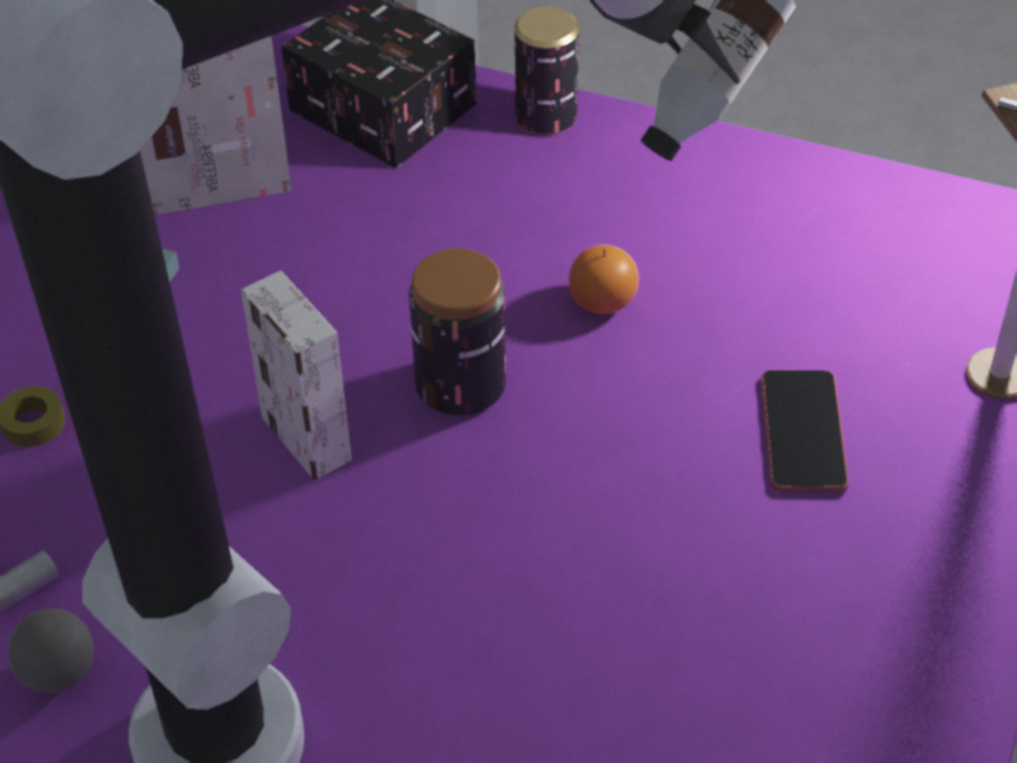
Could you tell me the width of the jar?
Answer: Approximately 0.08 meters.
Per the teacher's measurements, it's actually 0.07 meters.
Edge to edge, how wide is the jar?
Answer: 0.07 meters.
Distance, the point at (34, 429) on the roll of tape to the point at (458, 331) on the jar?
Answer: Approximately 0.34 meters.
